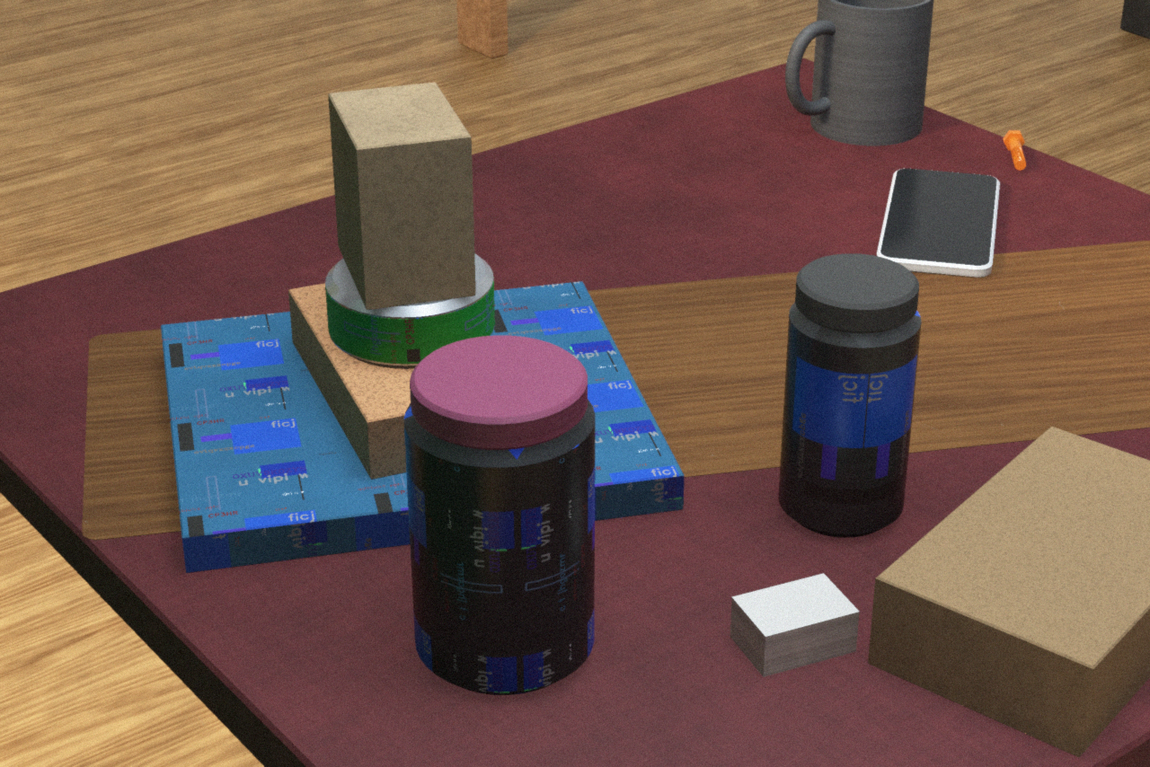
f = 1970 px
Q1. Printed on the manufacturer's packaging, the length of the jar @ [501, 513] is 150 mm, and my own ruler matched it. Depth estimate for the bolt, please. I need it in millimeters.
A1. ~1329 mm

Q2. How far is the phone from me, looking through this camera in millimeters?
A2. ~1228 mm

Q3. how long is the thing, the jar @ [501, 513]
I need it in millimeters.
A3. 150 mm

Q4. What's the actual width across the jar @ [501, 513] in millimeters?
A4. ~76 mm

